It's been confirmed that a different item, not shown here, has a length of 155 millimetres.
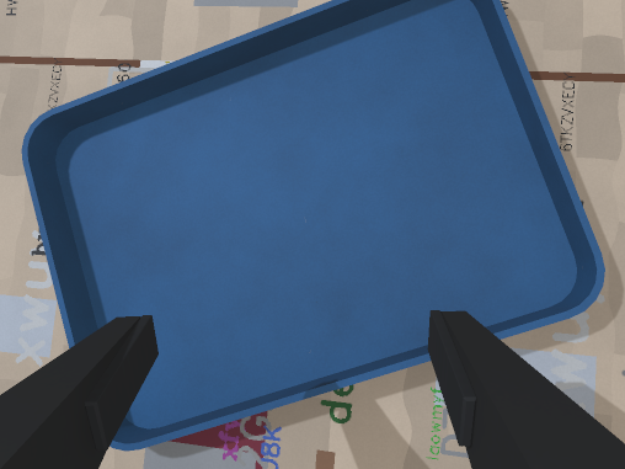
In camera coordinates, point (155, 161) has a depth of 204 millimetres.
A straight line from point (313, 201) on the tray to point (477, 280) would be 70 millimetres long.
